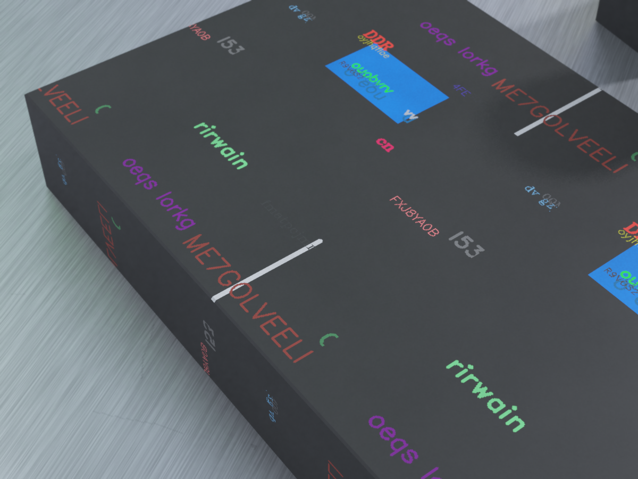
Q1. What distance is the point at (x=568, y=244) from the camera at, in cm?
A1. 40.2 cm

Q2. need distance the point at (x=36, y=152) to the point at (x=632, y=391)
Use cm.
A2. 30 cm

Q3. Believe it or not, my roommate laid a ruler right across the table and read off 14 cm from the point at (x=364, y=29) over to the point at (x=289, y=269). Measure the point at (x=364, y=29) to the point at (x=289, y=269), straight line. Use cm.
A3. 14 cm

